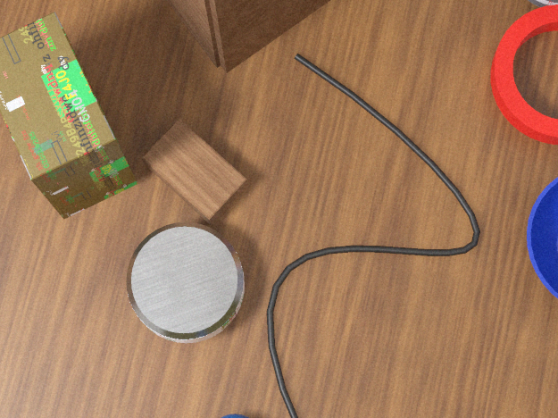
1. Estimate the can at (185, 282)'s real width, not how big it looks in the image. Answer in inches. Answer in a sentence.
The span of the can at (185, 282) from edge to edge is 3.4 inches.
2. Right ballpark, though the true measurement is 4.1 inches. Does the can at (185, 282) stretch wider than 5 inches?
no
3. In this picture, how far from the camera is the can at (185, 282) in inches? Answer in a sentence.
The depth of the can at (185, 282) is 52.9 inches.
